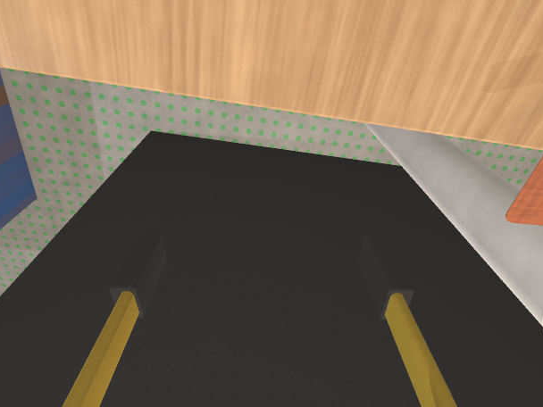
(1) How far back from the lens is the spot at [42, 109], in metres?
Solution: 0.934
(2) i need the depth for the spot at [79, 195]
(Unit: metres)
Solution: 1.106
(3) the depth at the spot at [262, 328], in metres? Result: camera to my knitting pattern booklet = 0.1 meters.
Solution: 0.445
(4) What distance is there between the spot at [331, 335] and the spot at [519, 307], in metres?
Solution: 0.387
